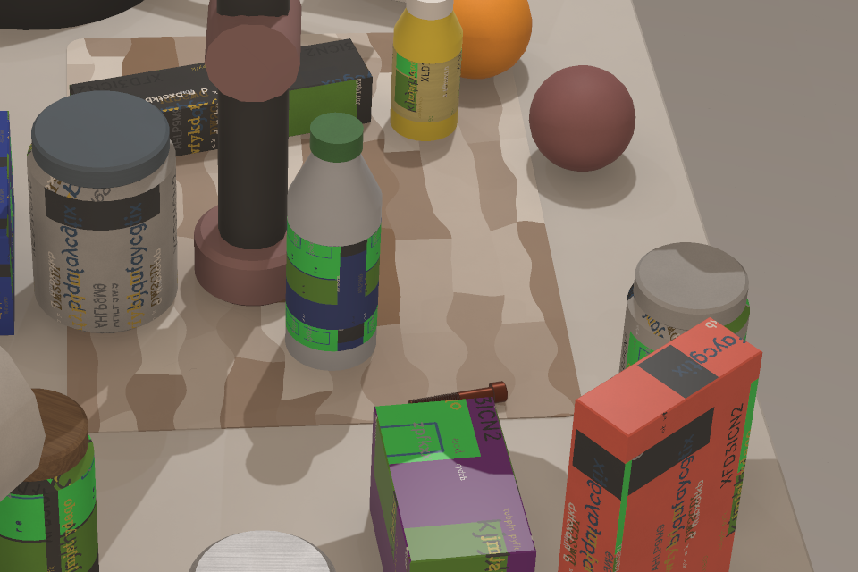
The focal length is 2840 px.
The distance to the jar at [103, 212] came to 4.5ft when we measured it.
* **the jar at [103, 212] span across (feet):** 0.2
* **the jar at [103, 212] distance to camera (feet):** 4.5
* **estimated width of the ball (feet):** 0.2
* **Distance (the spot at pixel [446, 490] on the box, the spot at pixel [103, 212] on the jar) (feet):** 0.8
